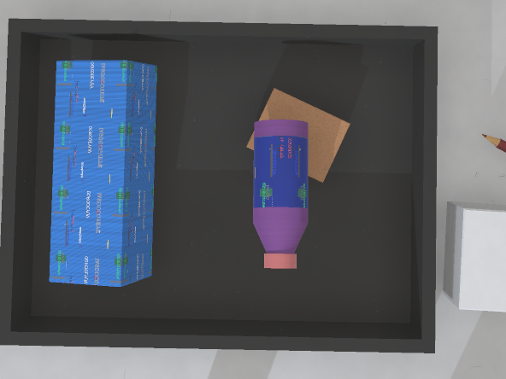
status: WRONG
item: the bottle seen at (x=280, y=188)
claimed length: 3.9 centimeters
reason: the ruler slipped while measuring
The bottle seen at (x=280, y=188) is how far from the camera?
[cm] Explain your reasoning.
Actual size: about 13.4 cm
Endpoints: (280, 119), (280, 267)
Size in pixels = 267 - 119 = 148 px
Focal length: about 940 px
Distance = focal length * actual size / size in pixels = 940 * 13.4 / 148 = 85.1 cm
